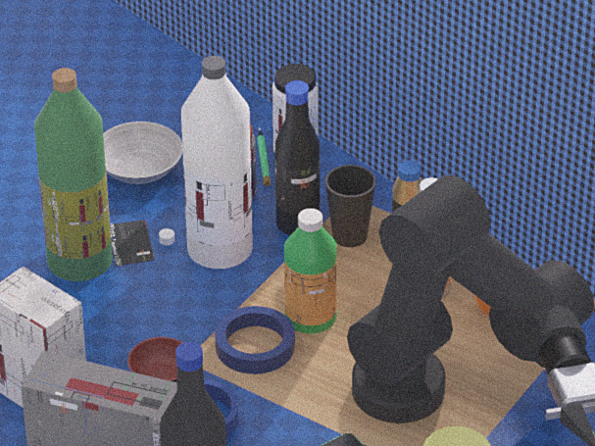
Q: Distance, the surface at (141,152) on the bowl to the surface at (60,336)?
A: 1.8 feet
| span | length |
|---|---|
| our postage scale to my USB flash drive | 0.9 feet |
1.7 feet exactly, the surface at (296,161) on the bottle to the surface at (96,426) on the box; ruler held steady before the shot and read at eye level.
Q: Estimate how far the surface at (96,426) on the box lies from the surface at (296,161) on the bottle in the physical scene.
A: 1.7 feet
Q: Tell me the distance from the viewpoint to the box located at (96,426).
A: 9.5 feet
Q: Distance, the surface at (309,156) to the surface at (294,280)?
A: 0.6 feet
